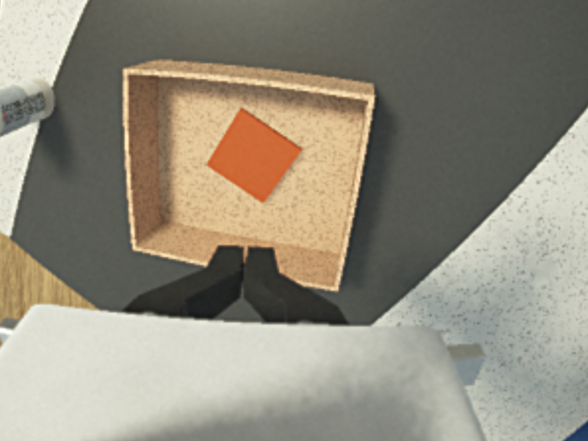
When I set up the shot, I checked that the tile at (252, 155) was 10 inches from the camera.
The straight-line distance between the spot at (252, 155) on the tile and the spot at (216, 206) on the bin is 2 inches.
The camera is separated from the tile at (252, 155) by 10 inches.
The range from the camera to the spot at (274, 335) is 2 inches.
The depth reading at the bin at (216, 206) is 11 inches.
